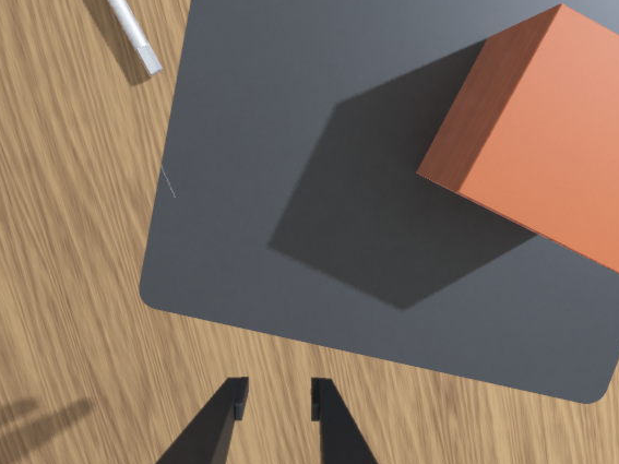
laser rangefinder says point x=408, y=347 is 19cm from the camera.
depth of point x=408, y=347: 19cm
